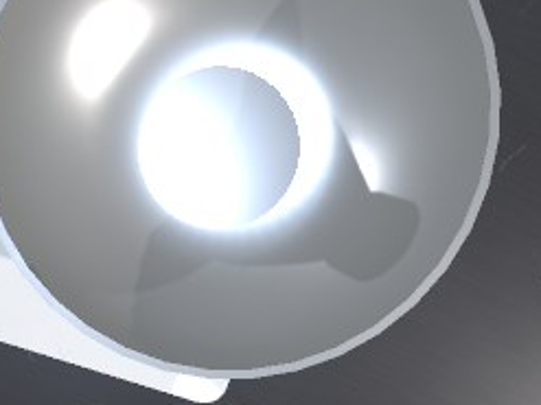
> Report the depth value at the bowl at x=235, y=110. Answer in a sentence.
It's 216 millimeters away.
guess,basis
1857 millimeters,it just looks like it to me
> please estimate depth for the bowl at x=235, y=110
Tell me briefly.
About 216 millimeters from the camera.
